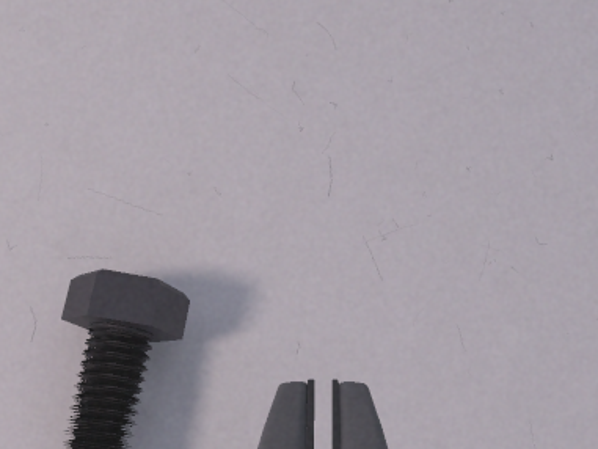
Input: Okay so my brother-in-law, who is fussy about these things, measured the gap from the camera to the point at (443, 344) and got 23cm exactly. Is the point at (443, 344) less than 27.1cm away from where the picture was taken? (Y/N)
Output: Y
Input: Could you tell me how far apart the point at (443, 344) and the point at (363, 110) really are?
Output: roughly 7.6cm
